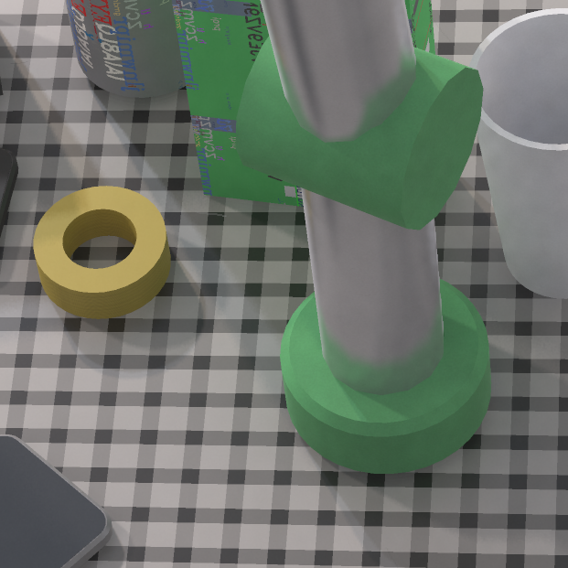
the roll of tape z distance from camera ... 150 cm.
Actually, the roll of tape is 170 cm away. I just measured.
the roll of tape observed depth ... 170 cm.
